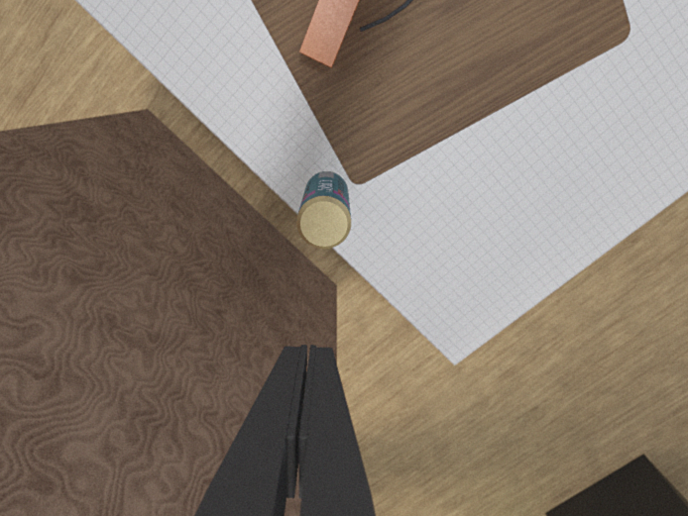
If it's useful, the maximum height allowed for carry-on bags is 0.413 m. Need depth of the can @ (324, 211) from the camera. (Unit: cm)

42.5 cm.

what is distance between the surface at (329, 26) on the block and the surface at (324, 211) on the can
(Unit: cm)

19 cm.

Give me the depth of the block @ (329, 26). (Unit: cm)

45.1 cm.

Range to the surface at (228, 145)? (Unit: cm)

53.2 cm.

